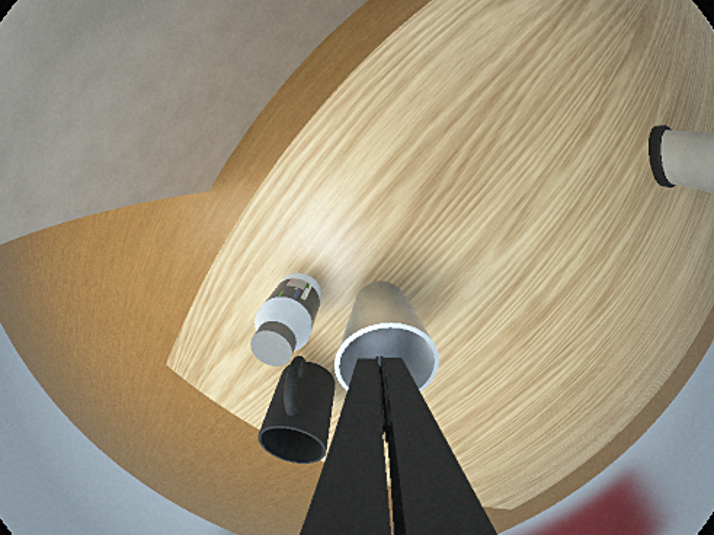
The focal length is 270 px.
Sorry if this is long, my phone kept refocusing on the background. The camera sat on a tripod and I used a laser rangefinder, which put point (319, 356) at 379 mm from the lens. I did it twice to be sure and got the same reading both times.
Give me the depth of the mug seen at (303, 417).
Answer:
281 mm from the camera.
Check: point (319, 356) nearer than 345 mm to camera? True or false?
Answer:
False.
